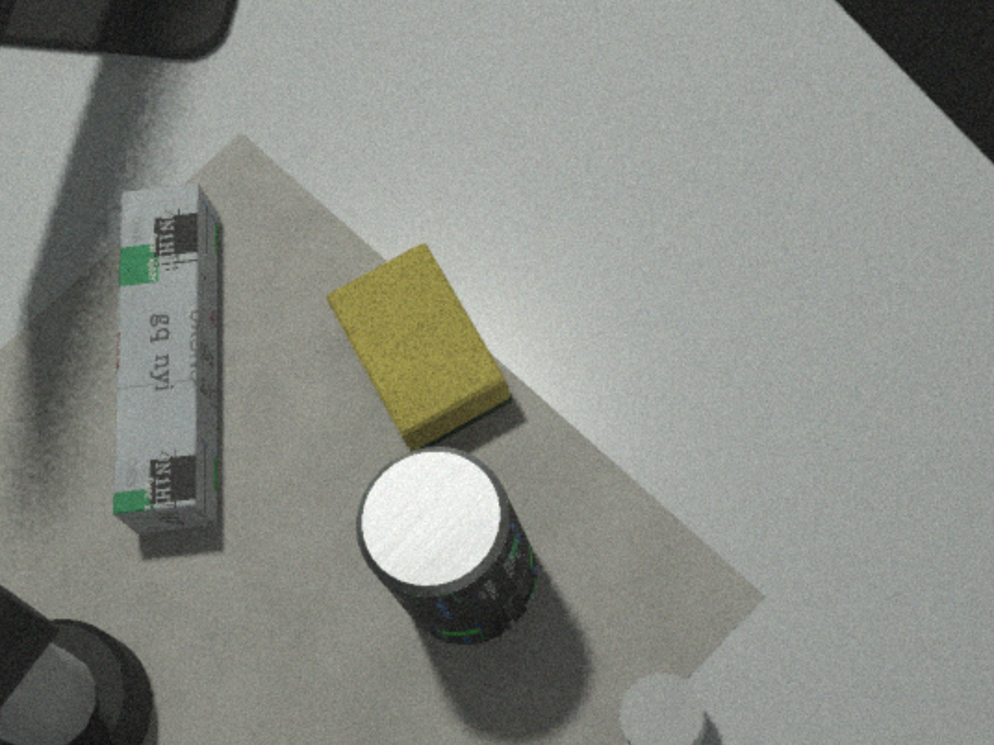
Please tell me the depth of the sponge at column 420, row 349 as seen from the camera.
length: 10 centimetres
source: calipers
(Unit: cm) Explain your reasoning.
Physical span ~ 10.0 cm, as given
Edges: (376, 269), (464, 428)
Span in pixels = sqrt((464 - 376)**2 + (428 - 269)**2) = 182 px
Focal length ~ 1630 px
Distance from the camera = focal length * physical span / span in pixels = 1630 * 10.0 / 182 = 89.6 cm
